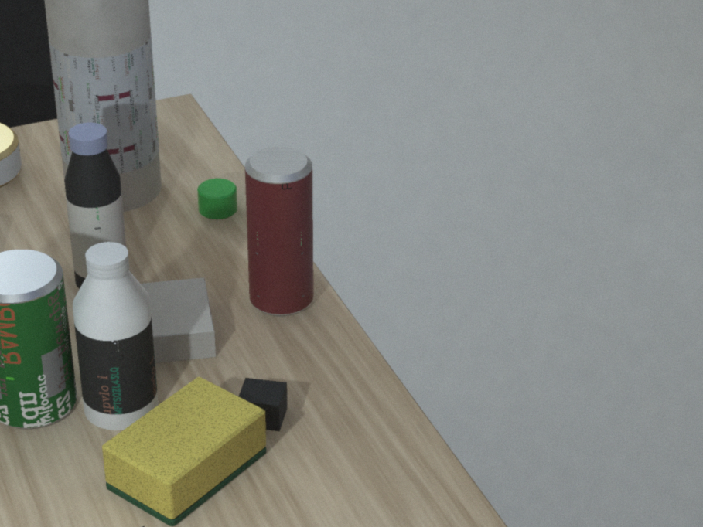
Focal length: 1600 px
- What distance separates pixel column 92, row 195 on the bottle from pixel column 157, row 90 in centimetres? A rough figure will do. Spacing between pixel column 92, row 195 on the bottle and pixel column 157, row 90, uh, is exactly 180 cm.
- 180 cm
